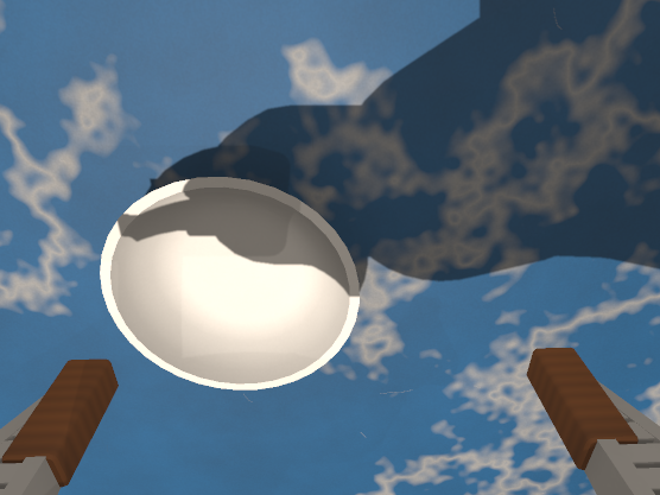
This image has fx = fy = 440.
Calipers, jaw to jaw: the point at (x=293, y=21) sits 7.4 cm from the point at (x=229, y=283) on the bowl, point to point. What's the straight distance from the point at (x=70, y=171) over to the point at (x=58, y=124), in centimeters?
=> 1.3 centimeters
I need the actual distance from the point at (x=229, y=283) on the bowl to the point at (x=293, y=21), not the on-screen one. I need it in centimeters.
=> 7.4 centimeters
